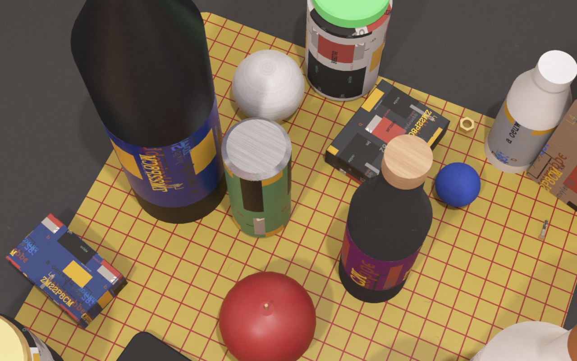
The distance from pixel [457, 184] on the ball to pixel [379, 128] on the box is 8.8 centimeters.
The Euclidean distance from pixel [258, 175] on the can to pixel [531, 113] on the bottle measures 22.9 centimeters.
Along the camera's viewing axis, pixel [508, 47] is 80.5 centimeters out.
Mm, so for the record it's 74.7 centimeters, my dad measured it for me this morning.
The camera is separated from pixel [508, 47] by 74.7 centimeters.
